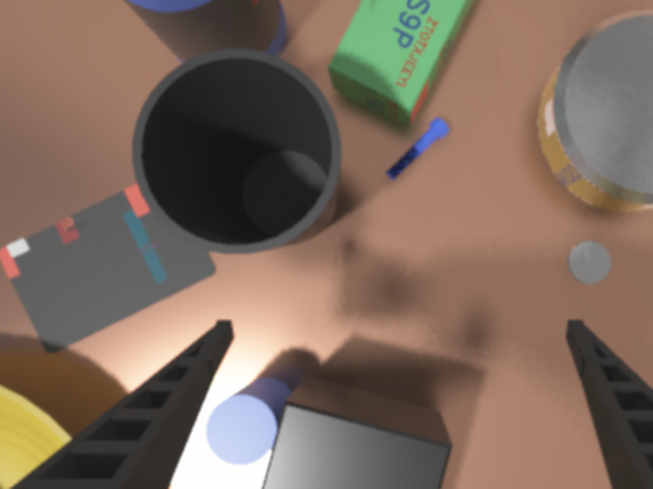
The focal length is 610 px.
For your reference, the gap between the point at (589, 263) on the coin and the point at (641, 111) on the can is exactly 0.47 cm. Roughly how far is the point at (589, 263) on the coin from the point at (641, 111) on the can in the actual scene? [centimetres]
It looks closer to 7.2 cm, so I'd double-check that 0.47 cm.
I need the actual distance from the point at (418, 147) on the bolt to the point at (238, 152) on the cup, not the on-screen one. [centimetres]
Roughly 8.1 cm
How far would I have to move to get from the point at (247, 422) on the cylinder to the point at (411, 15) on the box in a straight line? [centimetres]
Roughly 18.3 cm
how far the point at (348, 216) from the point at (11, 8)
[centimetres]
Roughly 18.5 cm
